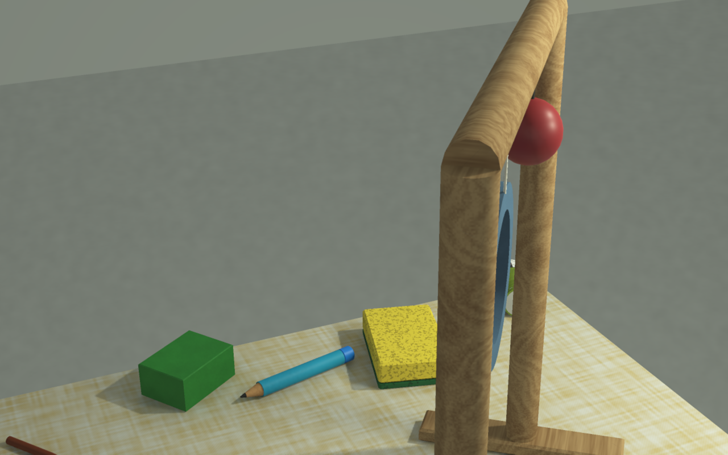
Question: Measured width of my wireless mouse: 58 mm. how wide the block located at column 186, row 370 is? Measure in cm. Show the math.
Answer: Distance from the camera ~ 92.1 cm
Edge pixels: (169, 343), (205, 396)
Apparent span = sqrt((205 - 169)**2 + (396 - 343)**2) = 64 px
Focal length ~ 1060 px
Physical span = distance from the camera * apparent span / focal length = 92.1 * 64 / 1060 = 5.6 cm
